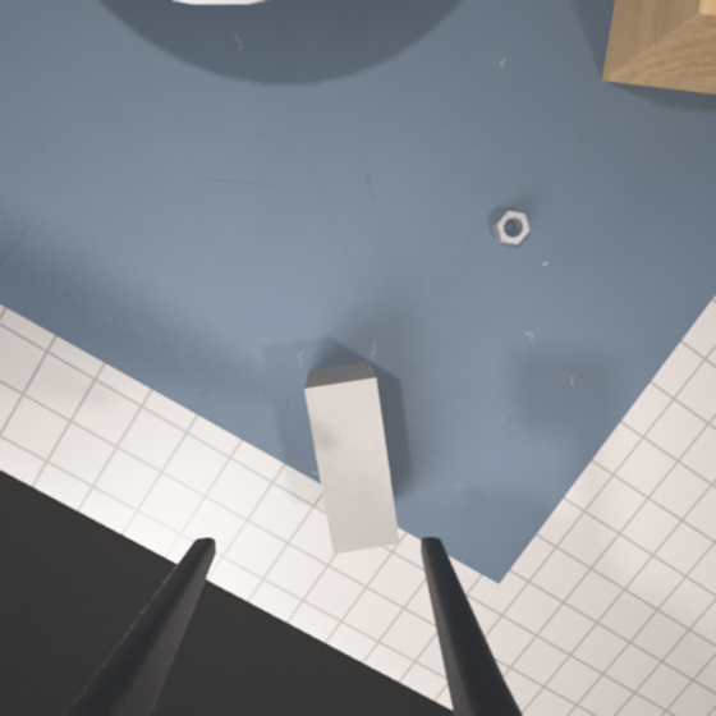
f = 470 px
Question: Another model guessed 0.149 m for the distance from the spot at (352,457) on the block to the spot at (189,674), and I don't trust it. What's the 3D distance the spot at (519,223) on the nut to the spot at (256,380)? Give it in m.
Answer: ~0.138 m

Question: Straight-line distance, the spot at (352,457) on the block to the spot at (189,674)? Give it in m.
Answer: Close to 1.292 m.

